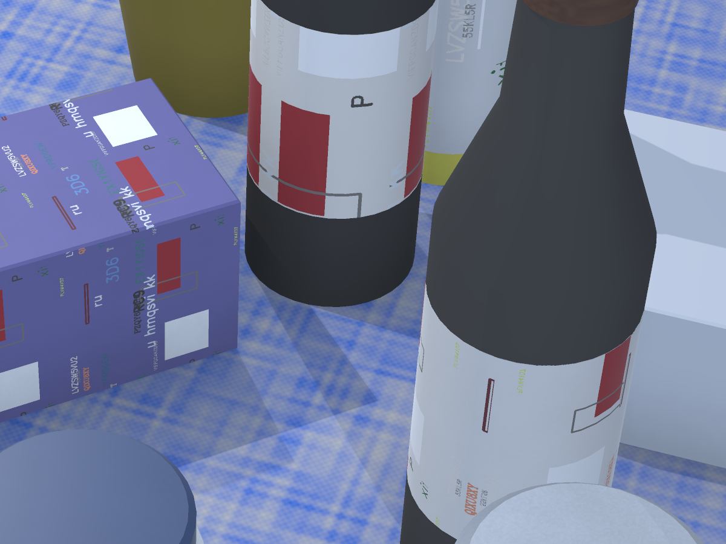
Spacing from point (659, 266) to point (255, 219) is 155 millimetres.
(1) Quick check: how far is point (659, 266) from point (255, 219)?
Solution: That's given as 155 millimetres.
